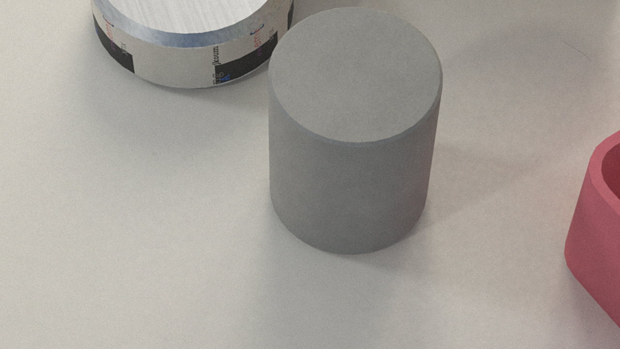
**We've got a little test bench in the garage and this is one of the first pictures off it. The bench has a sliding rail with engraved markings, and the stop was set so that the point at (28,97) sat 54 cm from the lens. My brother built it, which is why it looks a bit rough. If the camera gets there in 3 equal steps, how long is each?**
Going by the figure you gave, it's 18 cm.

